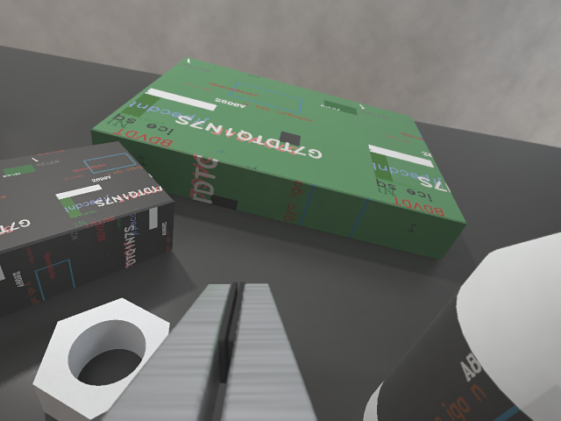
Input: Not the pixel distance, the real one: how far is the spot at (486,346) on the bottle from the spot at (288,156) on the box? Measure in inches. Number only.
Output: 7
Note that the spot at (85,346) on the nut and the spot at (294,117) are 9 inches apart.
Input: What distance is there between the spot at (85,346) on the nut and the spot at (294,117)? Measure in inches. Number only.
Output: 9
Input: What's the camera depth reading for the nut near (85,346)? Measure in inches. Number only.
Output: 5
